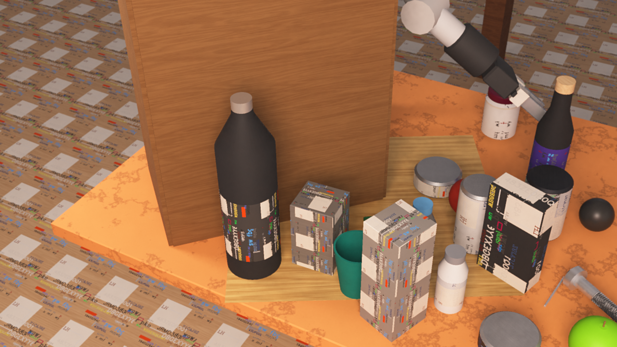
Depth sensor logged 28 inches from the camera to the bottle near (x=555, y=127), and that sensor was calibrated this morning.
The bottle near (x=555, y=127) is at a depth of 28 inches.
